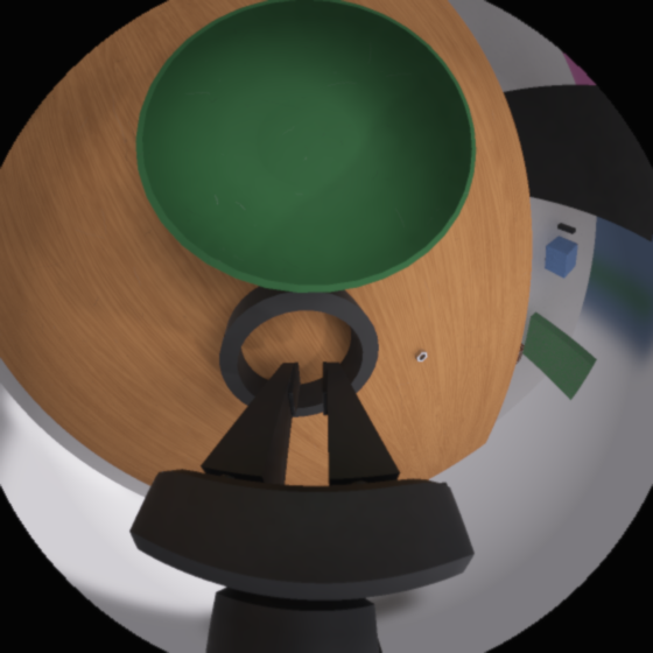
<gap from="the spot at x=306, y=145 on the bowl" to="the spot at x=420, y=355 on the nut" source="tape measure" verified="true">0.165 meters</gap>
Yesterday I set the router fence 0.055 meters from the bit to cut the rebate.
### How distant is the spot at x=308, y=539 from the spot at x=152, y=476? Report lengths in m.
around 0.367 meters

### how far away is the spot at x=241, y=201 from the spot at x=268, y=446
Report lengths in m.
around 0.098 meters

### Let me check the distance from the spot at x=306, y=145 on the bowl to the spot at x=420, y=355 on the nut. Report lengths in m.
0.165 meters

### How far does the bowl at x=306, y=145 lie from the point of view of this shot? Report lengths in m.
around 0.083 meters

